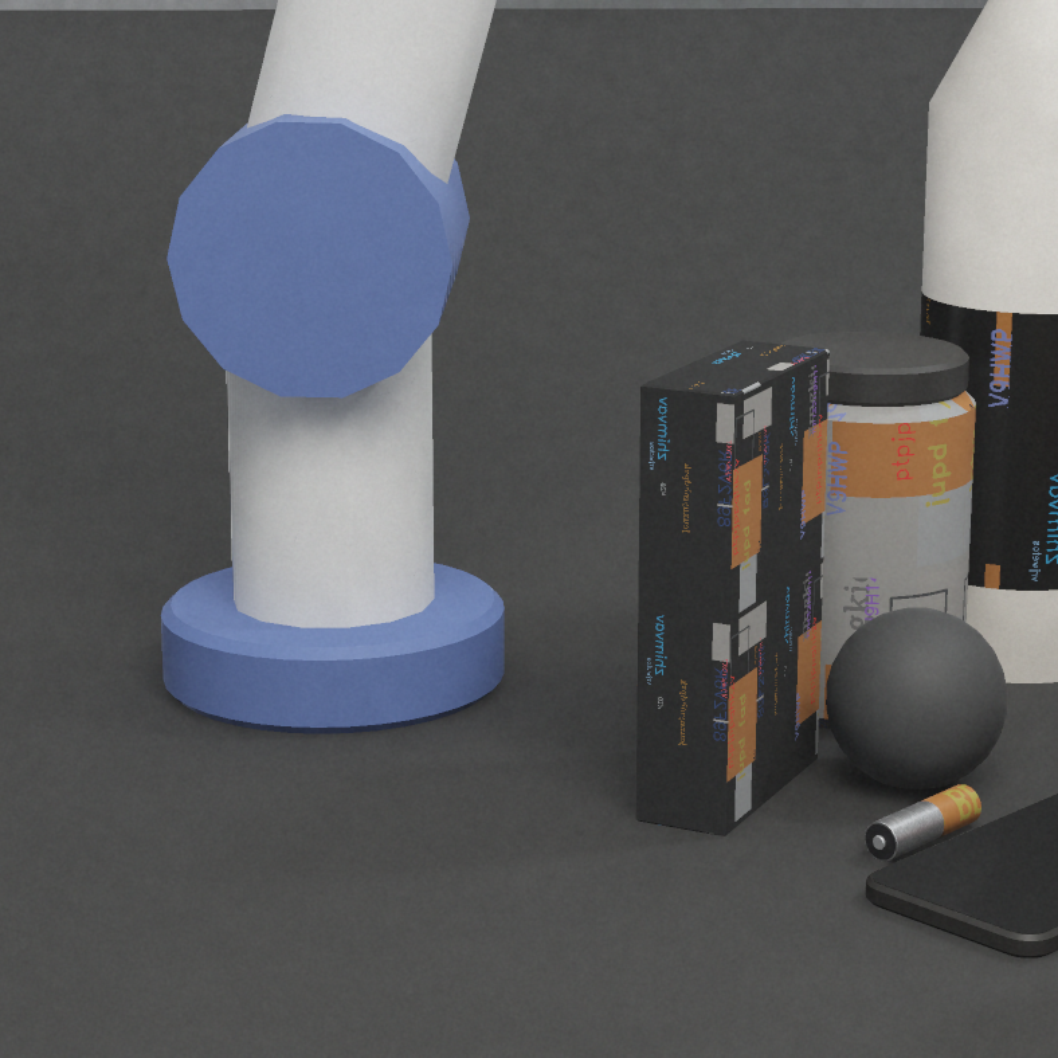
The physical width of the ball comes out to 7 cm.
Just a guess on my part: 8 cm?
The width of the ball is 7 cm.
